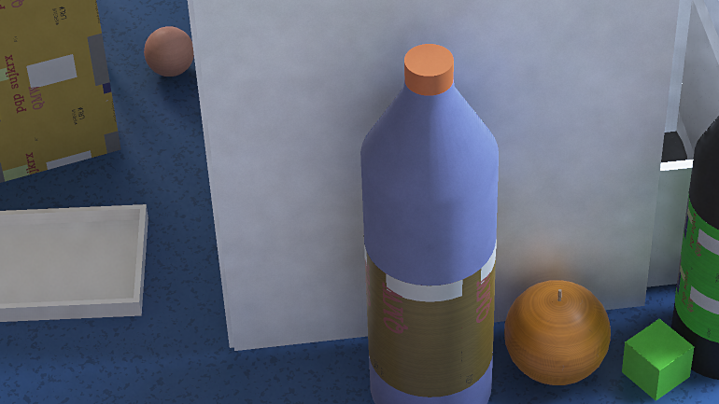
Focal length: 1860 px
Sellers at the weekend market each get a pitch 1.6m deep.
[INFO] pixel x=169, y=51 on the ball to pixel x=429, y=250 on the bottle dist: 0.459m
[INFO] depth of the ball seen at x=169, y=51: 1.564m
